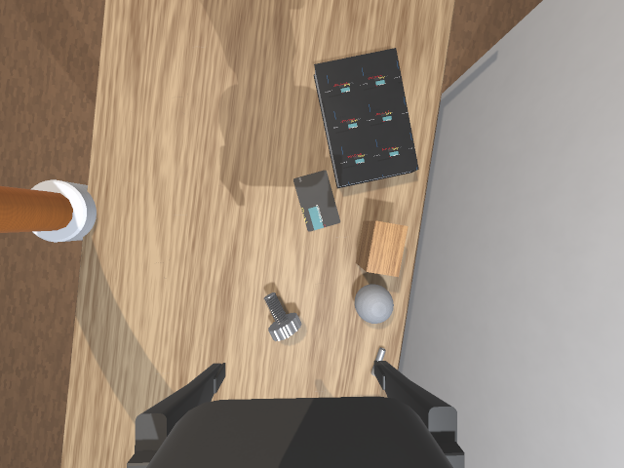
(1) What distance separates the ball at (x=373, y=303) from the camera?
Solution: About 34.9 cm.
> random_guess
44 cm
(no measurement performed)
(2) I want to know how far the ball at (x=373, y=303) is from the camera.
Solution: About 34.9 cm.
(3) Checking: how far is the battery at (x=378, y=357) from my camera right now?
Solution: About 40 cm.
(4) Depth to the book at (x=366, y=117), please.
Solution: About 36.4 cm.
